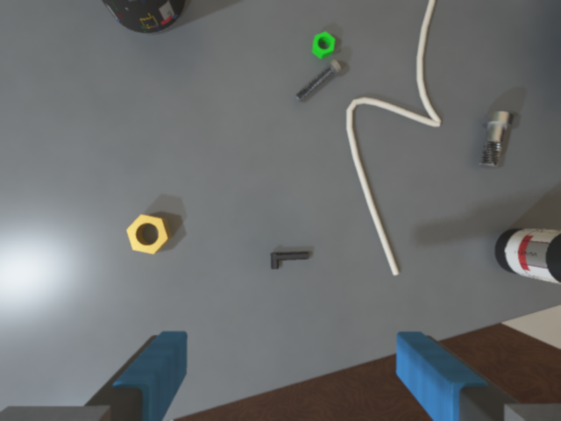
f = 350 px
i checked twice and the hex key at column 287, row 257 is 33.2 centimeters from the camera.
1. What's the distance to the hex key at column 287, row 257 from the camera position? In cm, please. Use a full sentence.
The hex key at column 287, row 257 has a depth from the camera of 33.2 centimetres.
